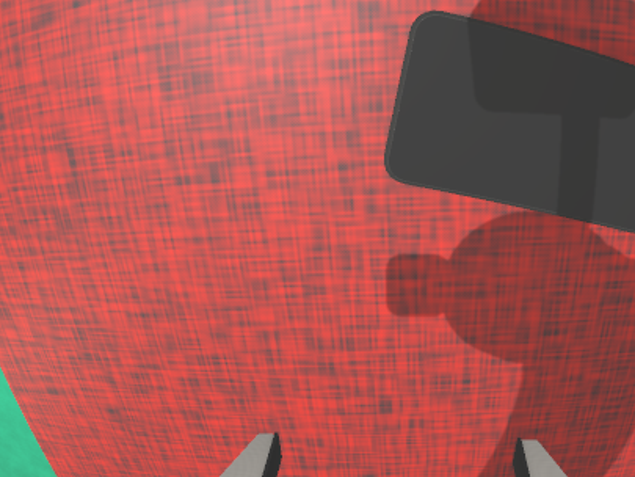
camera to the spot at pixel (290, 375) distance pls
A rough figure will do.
11 in
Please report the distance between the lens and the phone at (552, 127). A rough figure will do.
8 in
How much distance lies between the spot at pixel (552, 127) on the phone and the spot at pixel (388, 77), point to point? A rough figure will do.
3 in
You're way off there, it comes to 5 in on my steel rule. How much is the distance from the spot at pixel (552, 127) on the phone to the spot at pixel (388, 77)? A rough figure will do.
5 in
